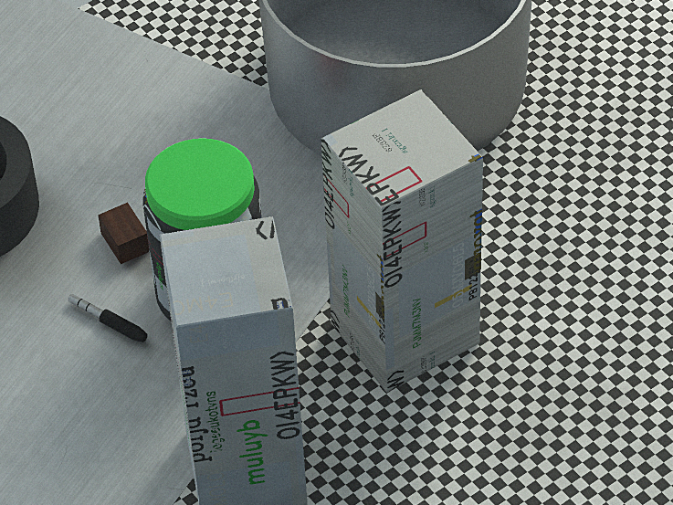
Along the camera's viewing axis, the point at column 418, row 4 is 2 meters out.
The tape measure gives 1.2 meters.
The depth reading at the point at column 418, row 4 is 1.2 meters.
